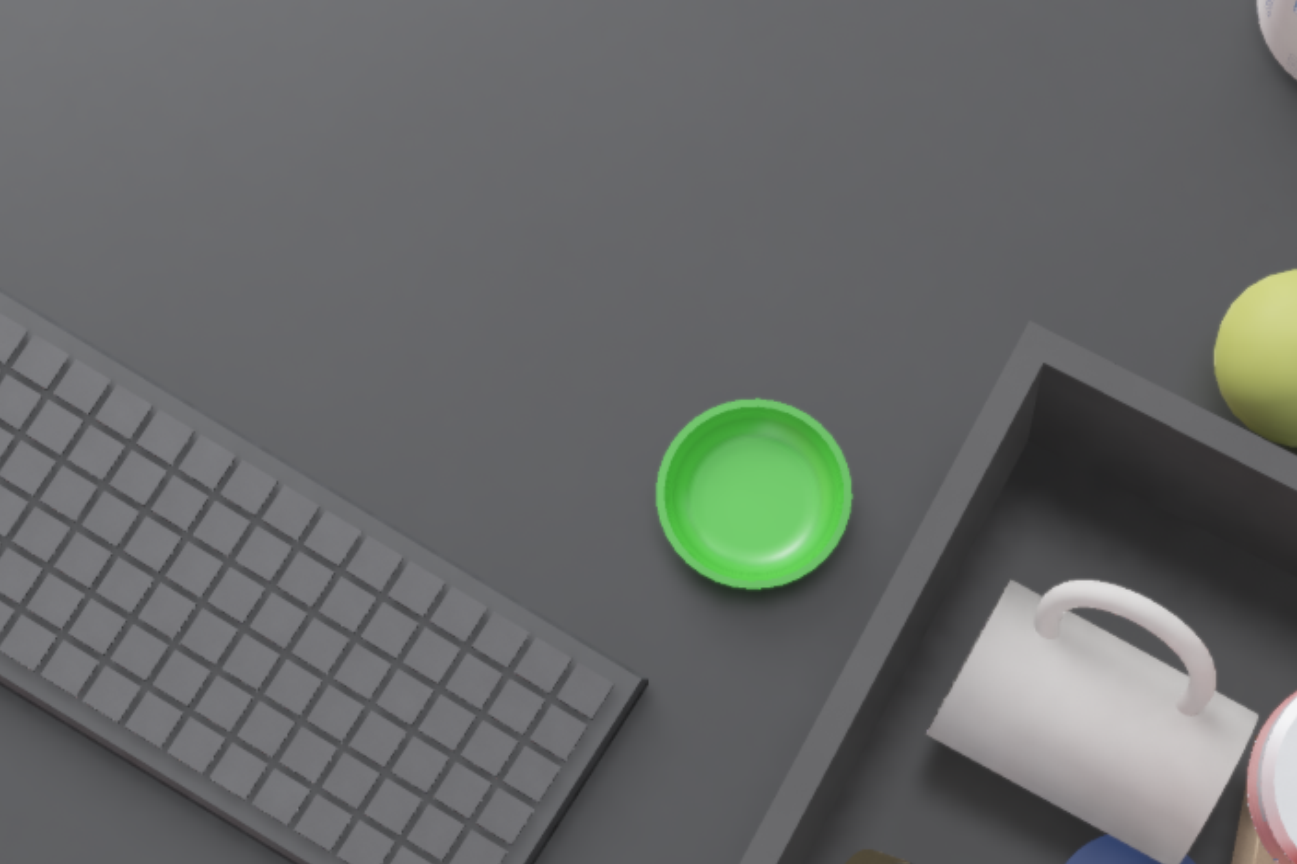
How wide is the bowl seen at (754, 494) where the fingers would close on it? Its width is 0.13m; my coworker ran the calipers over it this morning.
That's given as 0.13m.
